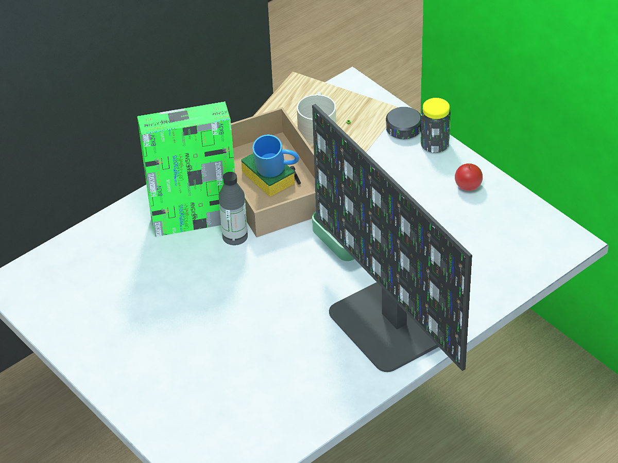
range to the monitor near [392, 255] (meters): 3.2
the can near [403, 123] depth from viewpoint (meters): 3.8
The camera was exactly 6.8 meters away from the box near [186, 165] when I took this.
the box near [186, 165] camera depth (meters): 6.8
